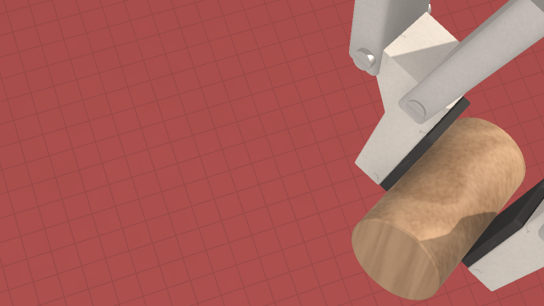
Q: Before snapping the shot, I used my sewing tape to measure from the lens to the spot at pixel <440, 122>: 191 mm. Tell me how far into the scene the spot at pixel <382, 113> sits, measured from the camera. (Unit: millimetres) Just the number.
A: 1191
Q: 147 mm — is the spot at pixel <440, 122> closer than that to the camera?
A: no
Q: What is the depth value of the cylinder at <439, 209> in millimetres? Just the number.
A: 195
